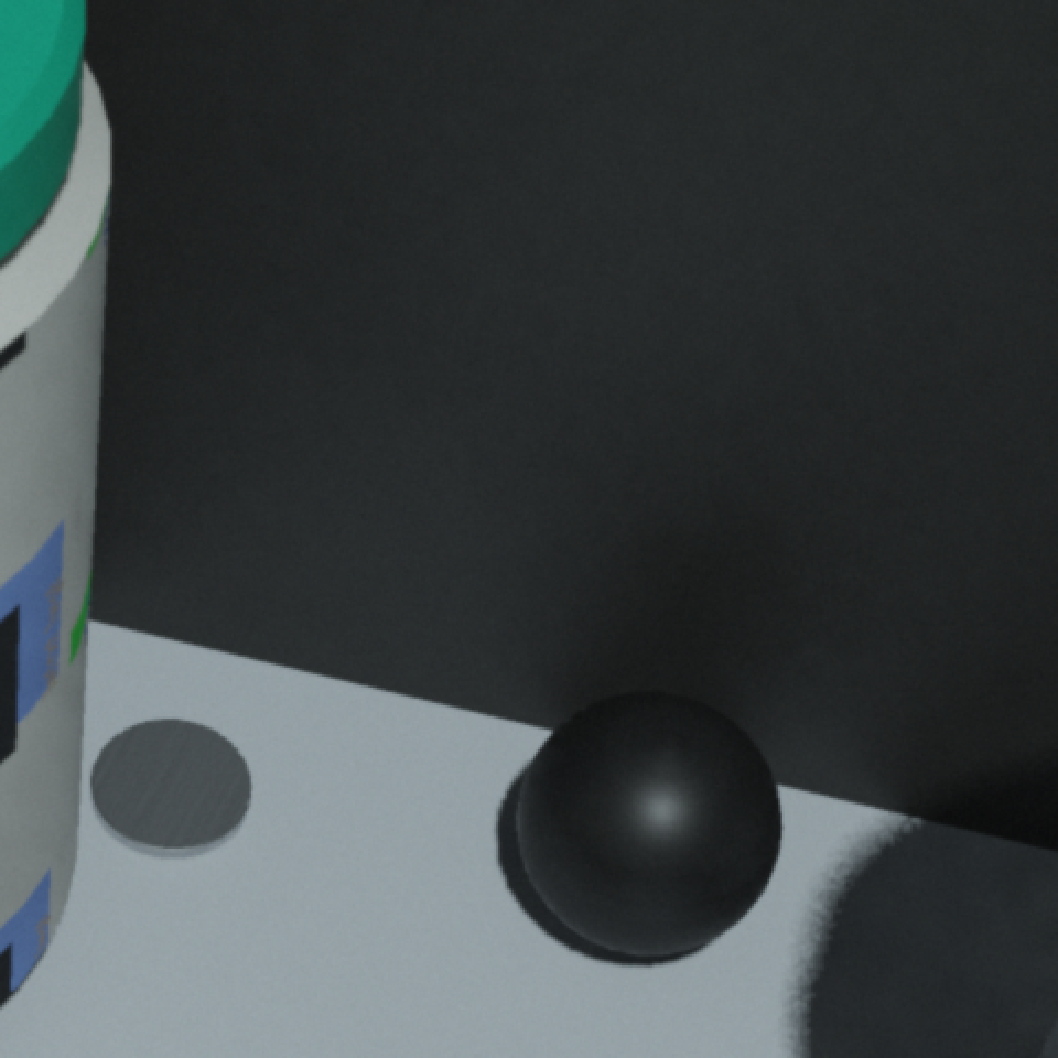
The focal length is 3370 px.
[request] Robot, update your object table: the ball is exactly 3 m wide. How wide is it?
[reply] 3 m can't be right. It looks like about 3 centimeters.
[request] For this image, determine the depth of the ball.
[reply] About 37.4 centimeters
